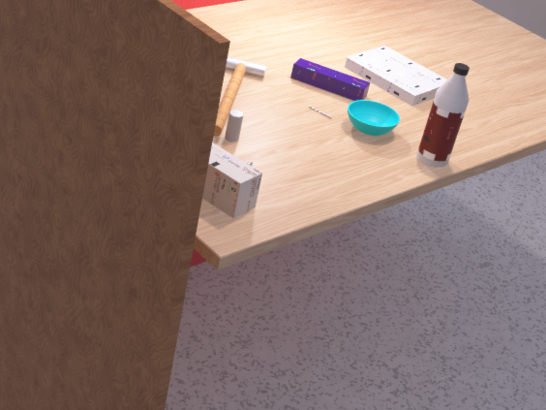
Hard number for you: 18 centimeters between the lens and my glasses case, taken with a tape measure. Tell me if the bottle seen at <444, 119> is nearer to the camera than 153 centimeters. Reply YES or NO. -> NO
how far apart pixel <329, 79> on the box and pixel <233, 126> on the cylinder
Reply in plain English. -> Roughly 37 centimeters in a straight line.
